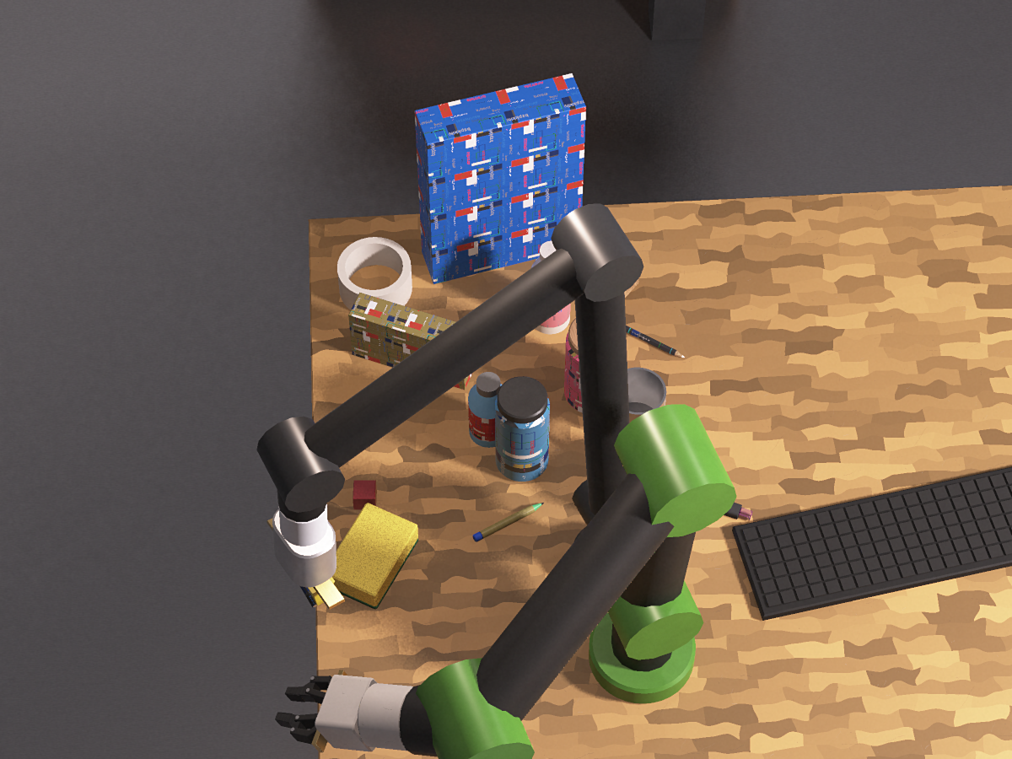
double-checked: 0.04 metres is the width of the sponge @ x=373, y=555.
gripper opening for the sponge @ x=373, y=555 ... 0.04 metres
